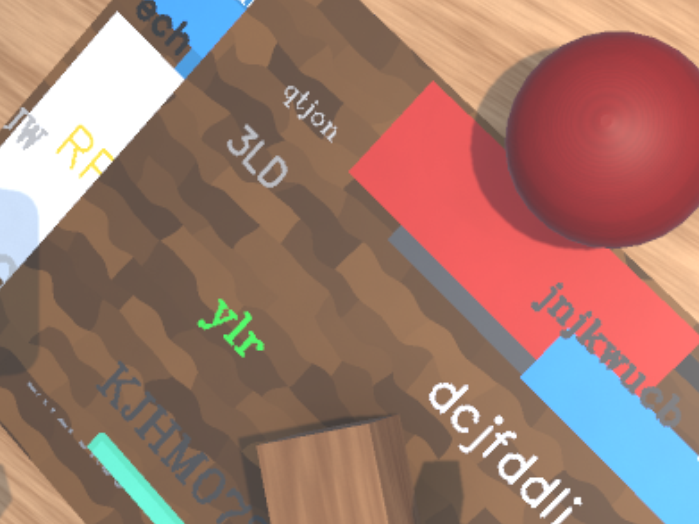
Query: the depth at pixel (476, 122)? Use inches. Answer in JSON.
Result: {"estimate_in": 15.8}
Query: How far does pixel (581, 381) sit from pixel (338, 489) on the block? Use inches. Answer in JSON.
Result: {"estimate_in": 3.9}
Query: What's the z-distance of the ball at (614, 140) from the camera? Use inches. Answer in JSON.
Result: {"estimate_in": 12.4}
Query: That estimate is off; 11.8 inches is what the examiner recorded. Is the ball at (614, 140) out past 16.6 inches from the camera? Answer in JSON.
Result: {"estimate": false}
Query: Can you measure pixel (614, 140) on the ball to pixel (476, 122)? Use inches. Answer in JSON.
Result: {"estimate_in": 3.5}
